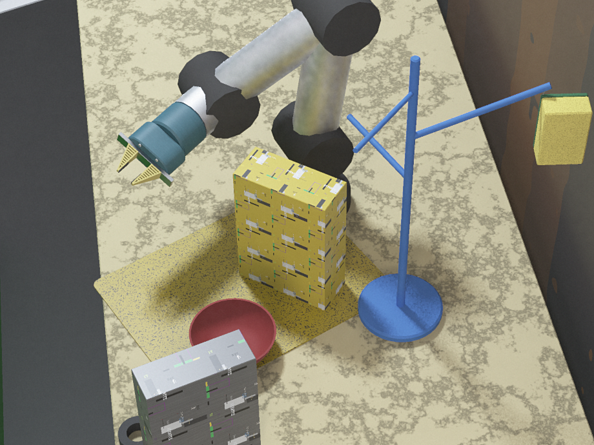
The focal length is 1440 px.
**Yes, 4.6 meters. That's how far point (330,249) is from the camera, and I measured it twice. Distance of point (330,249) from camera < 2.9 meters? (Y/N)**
N

